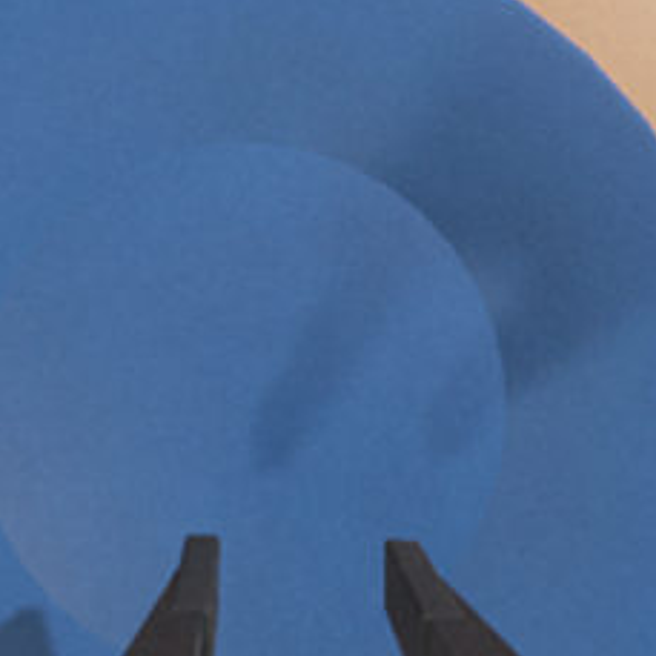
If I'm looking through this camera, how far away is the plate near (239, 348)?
14.8 cm

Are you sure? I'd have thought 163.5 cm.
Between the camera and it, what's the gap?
14.8 cm

